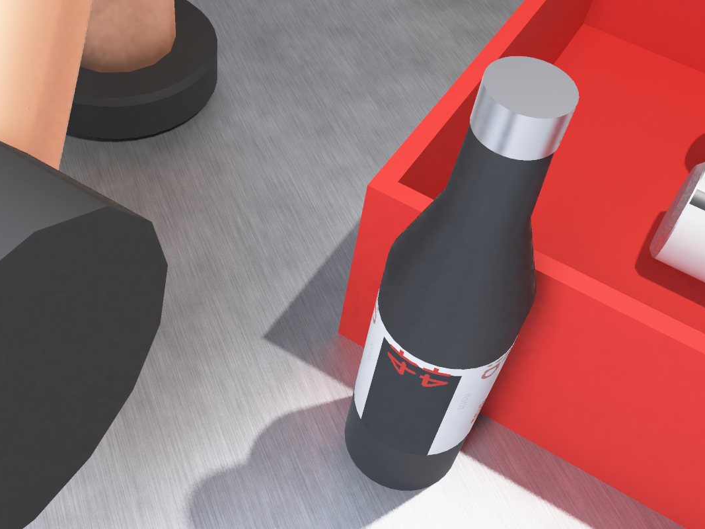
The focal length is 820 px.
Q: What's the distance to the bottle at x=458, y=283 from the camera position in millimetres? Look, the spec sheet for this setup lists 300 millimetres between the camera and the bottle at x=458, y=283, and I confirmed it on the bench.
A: 300
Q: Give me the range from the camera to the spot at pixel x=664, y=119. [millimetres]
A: 637
